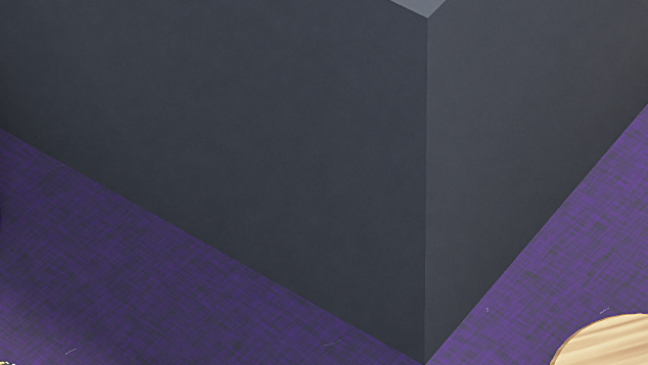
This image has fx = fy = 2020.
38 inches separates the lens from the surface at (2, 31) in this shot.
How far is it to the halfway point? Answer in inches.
It works out to 19 inches.
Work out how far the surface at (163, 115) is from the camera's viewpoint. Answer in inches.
36.4 inches.
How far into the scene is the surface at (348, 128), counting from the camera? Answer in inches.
That's 33 inches.
